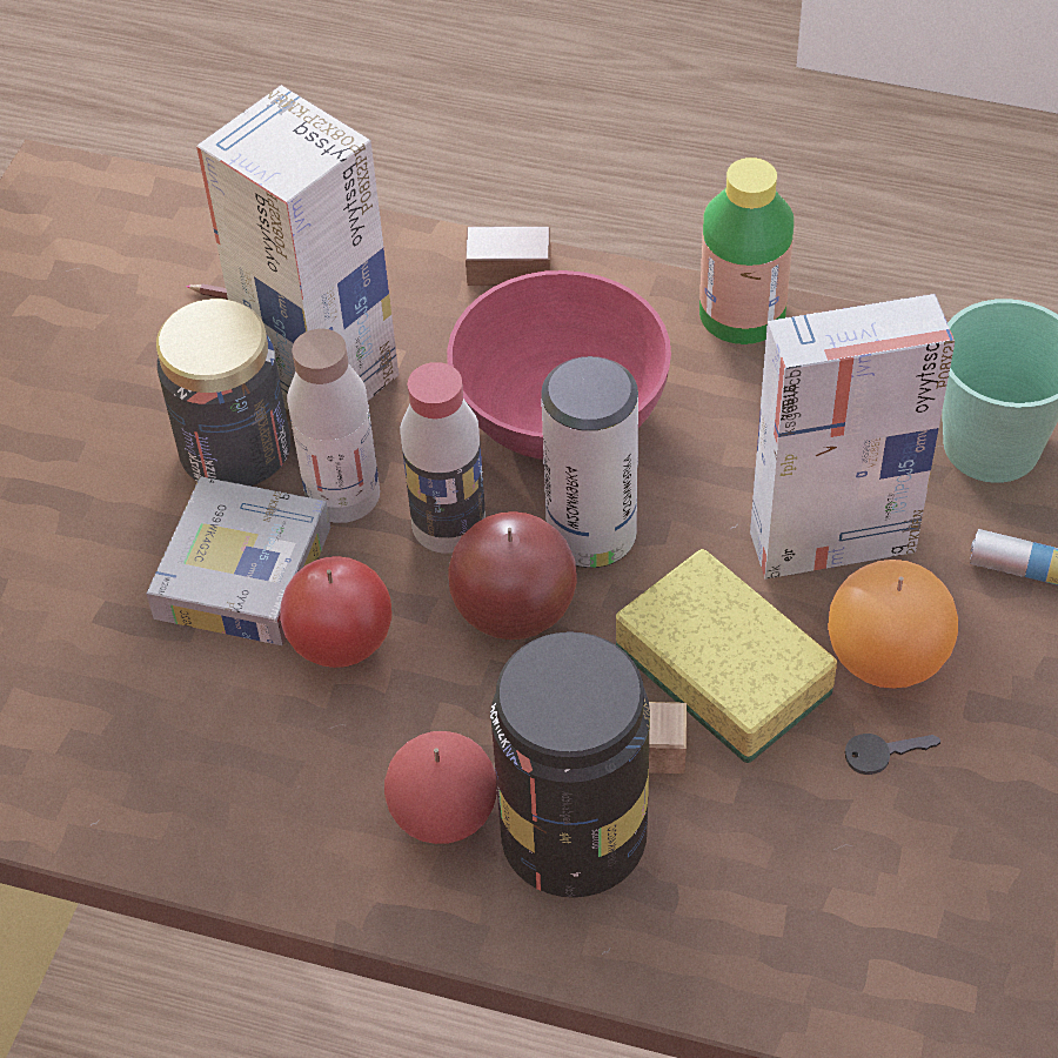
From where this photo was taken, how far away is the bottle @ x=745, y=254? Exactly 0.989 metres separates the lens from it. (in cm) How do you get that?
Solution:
Depth ≈ 98.9 cm (from the question)
No estimate is needed, so the answer is 98.9 cm.
